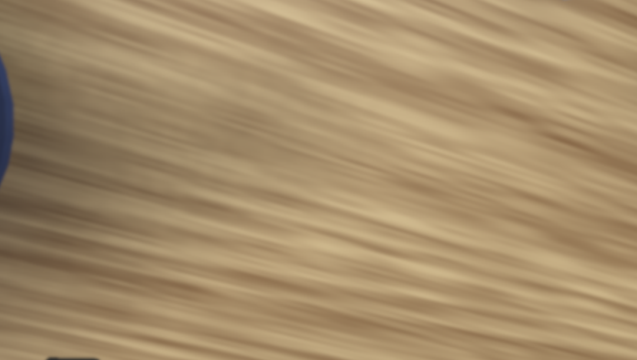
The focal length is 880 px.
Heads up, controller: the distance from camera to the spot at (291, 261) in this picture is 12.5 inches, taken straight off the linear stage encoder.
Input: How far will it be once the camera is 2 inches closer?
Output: That comes to 10.5 inches.
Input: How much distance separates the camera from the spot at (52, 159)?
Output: Depth: 11.3 inches.
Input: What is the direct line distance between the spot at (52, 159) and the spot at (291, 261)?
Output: Straight line: 3.5 inches.
